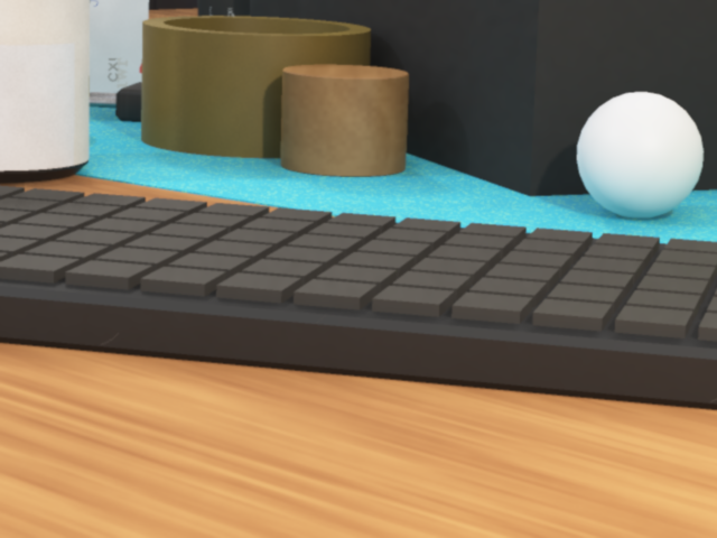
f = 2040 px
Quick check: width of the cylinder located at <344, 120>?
around 0.047m
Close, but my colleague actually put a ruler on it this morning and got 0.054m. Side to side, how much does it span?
0.054m
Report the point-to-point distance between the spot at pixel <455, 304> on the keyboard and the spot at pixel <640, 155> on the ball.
around 0.247m
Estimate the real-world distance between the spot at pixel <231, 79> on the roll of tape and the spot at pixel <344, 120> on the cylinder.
around 0.07m
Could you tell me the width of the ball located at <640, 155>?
around 0.047m
